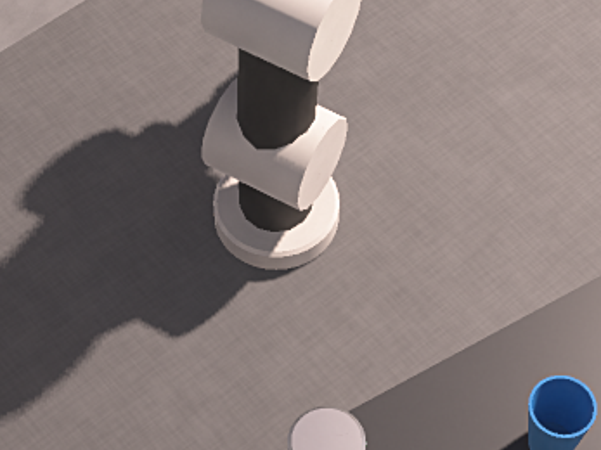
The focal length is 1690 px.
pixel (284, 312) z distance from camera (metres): 1.8
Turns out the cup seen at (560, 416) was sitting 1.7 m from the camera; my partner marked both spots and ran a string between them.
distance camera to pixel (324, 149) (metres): 1.7
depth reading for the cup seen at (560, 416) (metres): 1.7
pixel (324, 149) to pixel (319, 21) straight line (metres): 0.2
